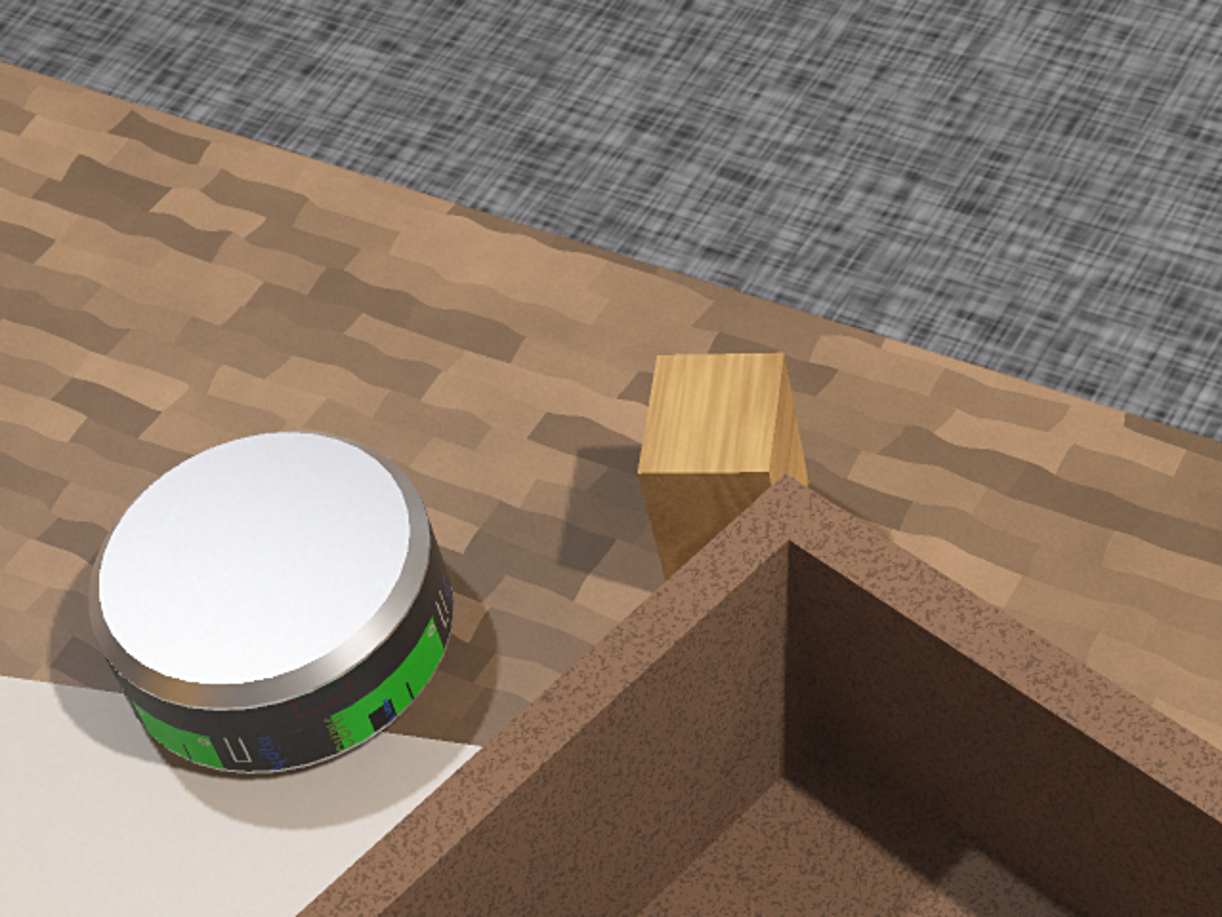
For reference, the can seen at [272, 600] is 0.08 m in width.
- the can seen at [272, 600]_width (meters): 0.08
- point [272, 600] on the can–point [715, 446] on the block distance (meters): 0.108
